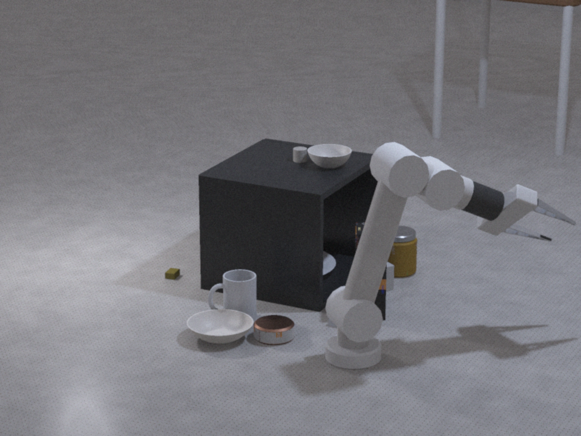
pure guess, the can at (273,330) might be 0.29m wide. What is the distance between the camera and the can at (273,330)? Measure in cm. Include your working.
Real size ≈ 8.4 cm
Edge pixels: (253, 330), (294, 330)
Size in pixels = 294 - 253 = 41 px
Focal length ≈ 1550 px
Distance = focal length * real size / size in pixels = 1550 * 8.4 / 41 = 317.6 cm
